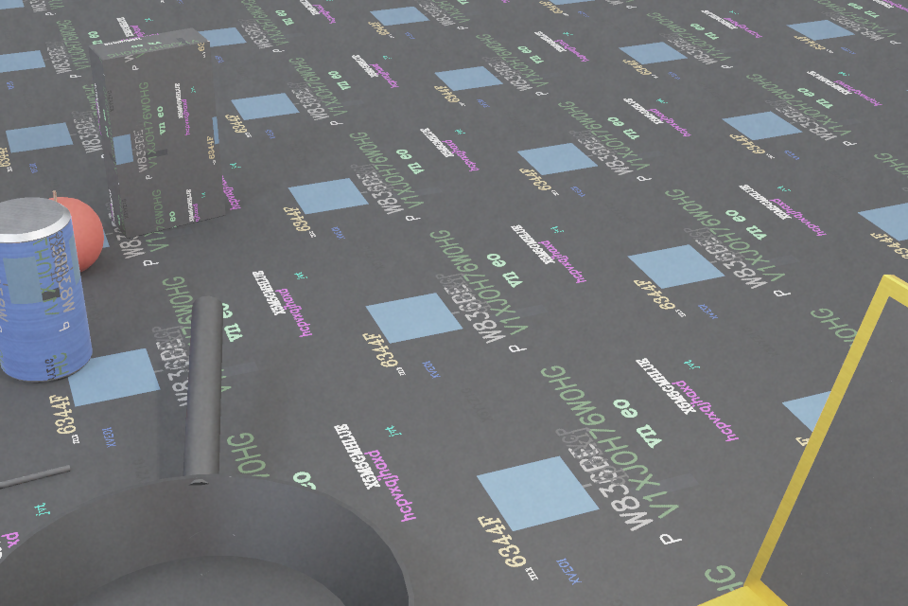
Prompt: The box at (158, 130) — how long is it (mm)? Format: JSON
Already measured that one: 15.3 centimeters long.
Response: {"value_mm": 153}

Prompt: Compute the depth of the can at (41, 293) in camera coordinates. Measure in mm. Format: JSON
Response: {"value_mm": 844}

